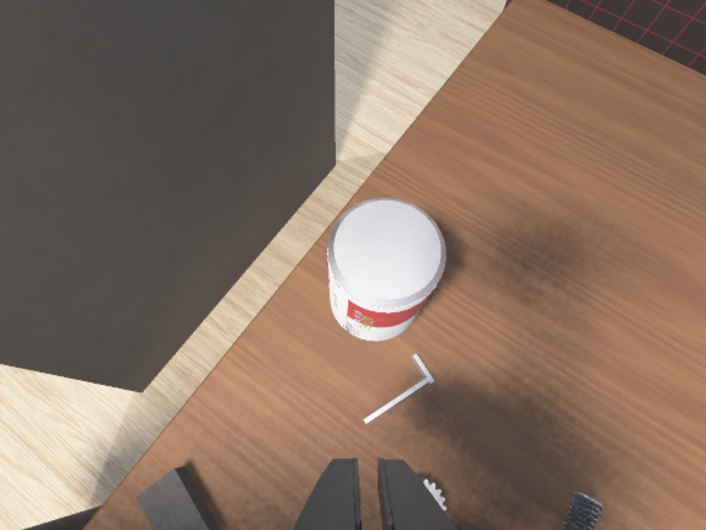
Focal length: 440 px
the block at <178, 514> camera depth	29 cm
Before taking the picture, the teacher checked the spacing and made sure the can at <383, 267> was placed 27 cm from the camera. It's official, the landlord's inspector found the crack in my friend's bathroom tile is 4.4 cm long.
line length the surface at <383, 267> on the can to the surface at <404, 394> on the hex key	13 cm
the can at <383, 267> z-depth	27 cm
